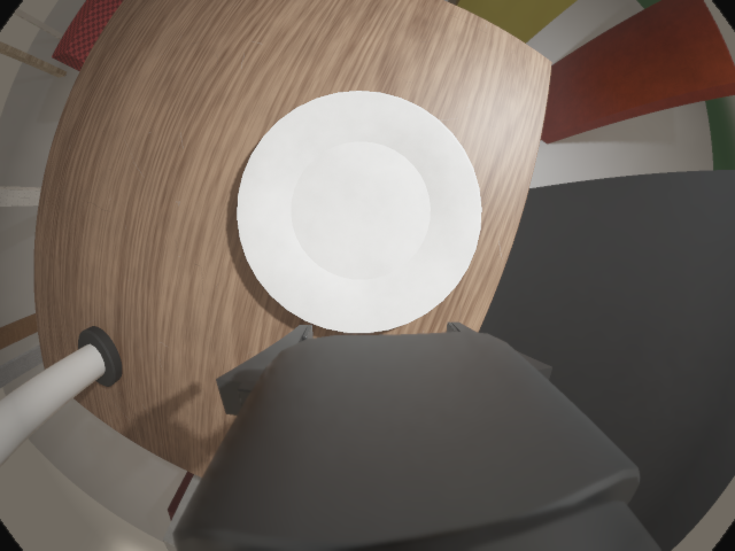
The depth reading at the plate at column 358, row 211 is 0.25 meters.
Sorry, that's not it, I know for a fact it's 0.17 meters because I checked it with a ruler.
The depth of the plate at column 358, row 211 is 0.17 meters.
